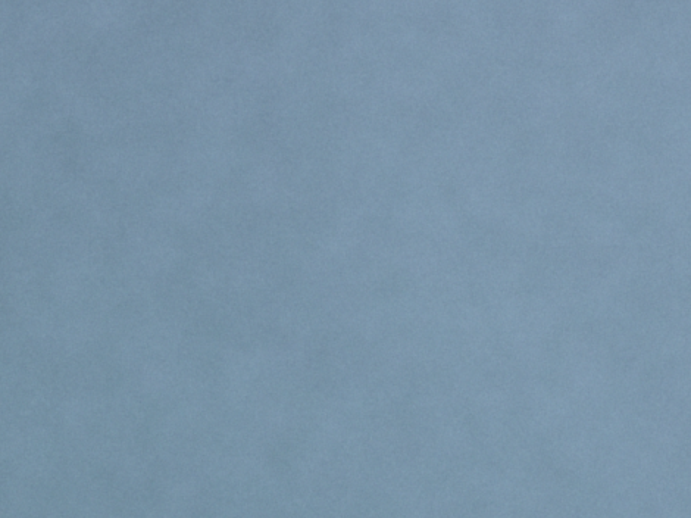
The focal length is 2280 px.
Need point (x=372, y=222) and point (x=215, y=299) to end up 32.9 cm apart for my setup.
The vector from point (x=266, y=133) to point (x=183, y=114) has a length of 1 cm.
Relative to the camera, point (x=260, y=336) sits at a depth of 20.8 cm.
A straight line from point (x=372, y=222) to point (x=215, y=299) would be 2.4 cm long.
